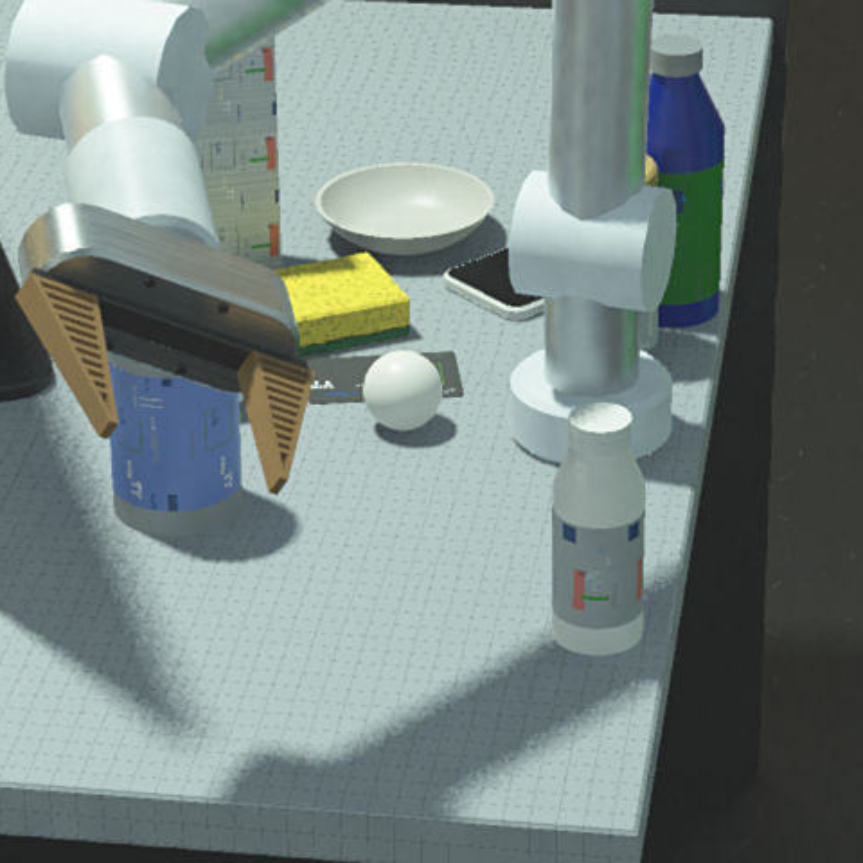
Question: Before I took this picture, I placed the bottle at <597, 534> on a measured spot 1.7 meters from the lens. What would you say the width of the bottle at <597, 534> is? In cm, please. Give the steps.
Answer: Distance ≈ 170.0 cm (given)
Opposite edges: (552, 528), (644, 528)
Span in pixels = 644 - 552 = 92 px
Focal length ≈ 3640 px
Actual span = distance × span in pixels / focal length = 170.0 × 92 / 3640 = 4.3 cm
